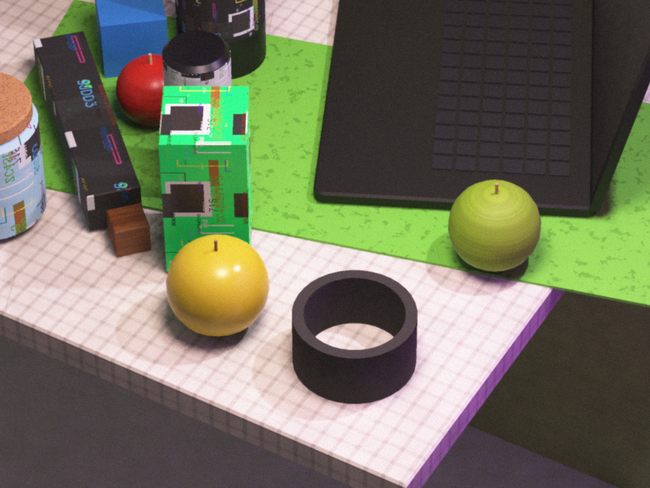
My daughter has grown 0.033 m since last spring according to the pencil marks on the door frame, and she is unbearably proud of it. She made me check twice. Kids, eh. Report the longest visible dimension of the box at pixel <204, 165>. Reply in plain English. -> I make the box at pixel <204, 165> about 0.11 m.
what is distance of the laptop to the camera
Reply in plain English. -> That's 2.11 m.
